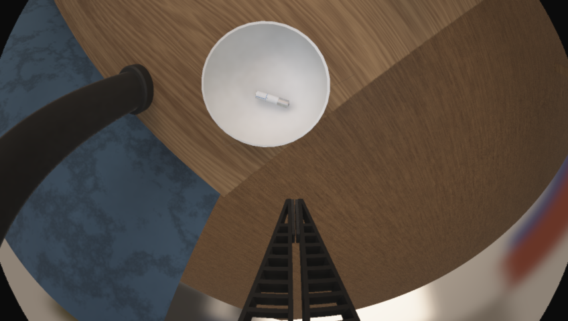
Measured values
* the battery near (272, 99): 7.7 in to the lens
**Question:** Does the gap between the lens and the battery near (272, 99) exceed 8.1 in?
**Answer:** no

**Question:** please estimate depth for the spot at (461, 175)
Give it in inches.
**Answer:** 36 in

